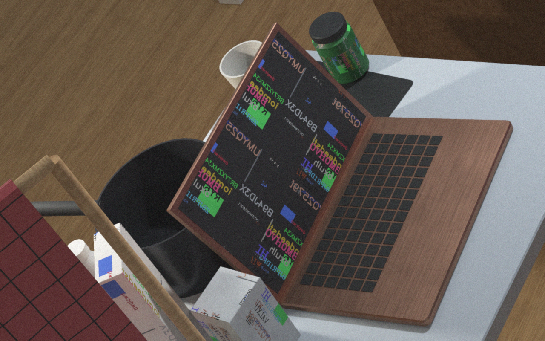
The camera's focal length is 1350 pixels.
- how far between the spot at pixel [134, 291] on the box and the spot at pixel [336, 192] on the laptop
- ~0.34m
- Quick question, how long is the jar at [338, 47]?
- ~0.11m
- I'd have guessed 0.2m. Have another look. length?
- ~0.11m
